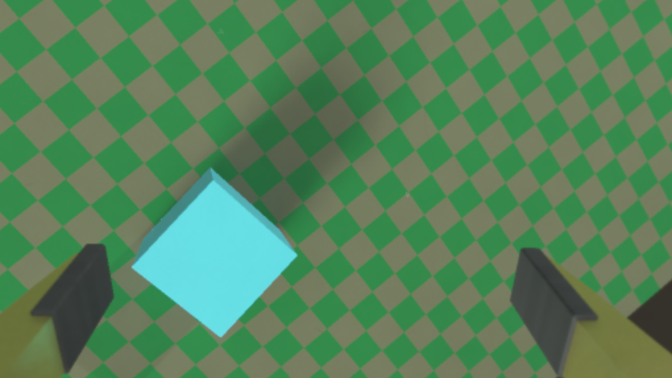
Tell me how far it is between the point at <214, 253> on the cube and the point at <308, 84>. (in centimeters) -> Roughly 7.3 cm.
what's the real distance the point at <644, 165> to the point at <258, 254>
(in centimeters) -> Roughly 17.9 cm.
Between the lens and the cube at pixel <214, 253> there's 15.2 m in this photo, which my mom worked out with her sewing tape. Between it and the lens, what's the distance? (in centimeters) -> About 15.2 cm, going by the photo. Is 15.2 m a typo?
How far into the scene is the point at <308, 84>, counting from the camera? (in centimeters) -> Roughly 18.8 cm.
